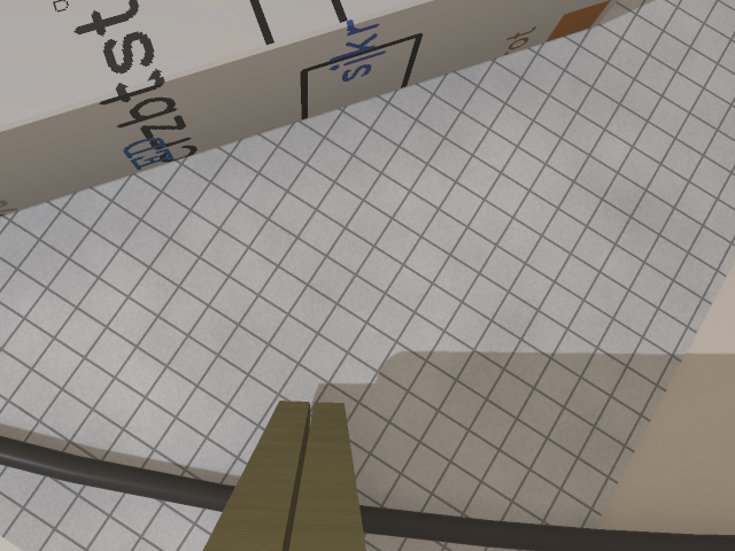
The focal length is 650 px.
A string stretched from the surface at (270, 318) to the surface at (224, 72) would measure 0.06 m.
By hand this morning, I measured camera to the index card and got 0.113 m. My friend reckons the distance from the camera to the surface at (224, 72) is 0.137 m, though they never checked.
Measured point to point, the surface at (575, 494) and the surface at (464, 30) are 0.116 m apart.
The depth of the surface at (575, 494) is 0.163 m.
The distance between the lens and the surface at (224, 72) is 0.135 m.
